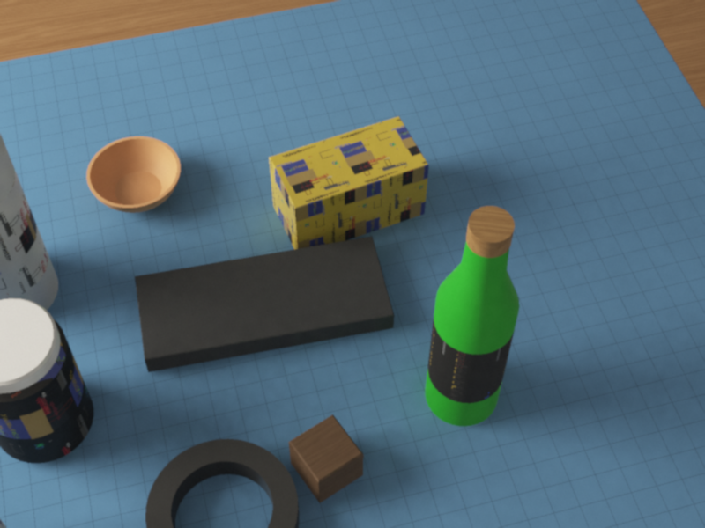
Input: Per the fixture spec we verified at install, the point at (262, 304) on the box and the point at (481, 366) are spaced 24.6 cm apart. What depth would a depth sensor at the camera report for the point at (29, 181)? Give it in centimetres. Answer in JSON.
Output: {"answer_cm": 117.1}
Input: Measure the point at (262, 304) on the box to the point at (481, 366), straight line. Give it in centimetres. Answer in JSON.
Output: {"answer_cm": 24.6}
